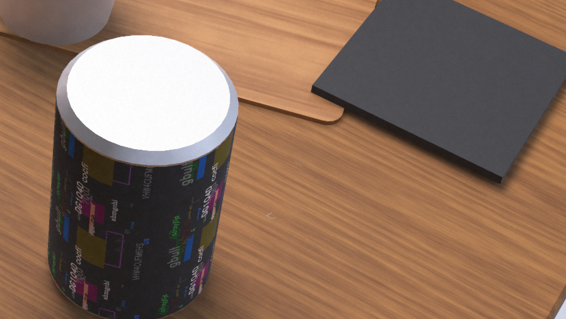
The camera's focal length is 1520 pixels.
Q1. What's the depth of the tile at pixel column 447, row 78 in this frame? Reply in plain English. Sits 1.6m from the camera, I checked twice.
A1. Relative to the camera, the tile at pixel column 447, row 78 sits at a depth of 1.6m.

